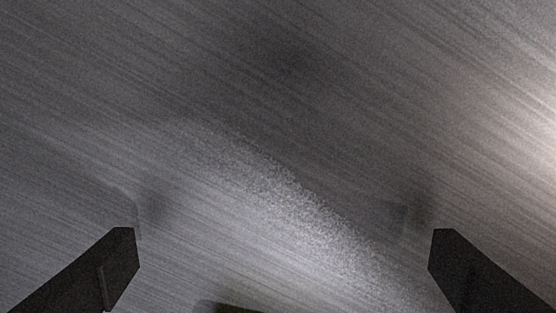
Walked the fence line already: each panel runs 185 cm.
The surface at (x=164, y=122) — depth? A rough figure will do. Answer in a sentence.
The surface at (x=164, y=122) has a depth from the camera of 9 cm.
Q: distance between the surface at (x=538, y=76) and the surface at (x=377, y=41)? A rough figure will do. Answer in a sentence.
The surface at (x=538, y=76) and the surface at (x=377, y=41) are 4 cm apart.
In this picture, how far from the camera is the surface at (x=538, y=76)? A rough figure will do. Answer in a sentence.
The depth of the surface at (x=538, y=76) is 9 cm.
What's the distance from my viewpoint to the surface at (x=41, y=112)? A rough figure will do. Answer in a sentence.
Seen from the camera, the surface at (x=41, y=112) lies at a depth of 9 cm.
